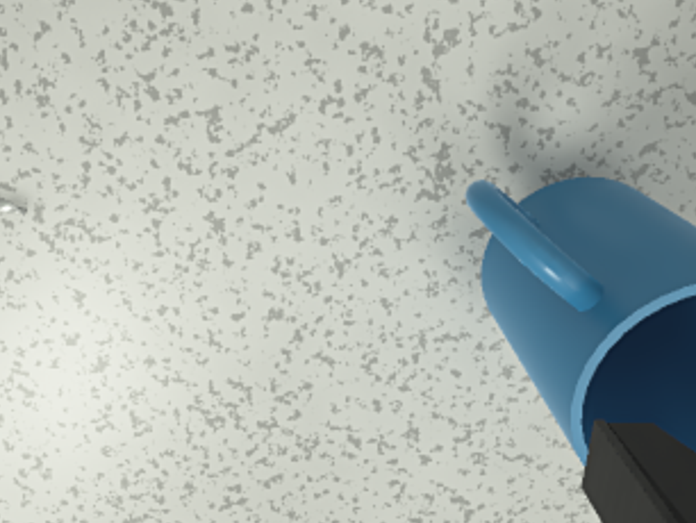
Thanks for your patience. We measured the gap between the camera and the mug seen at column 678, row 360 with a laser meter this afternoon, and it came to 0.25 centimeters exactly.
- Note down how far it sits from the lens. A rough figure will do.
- That 0.25 centimeters doesn't fit this picture. I'd estimate 28 centimeters.
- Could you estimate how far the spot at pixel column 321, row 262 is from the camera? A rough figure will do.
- 29 centimeters.
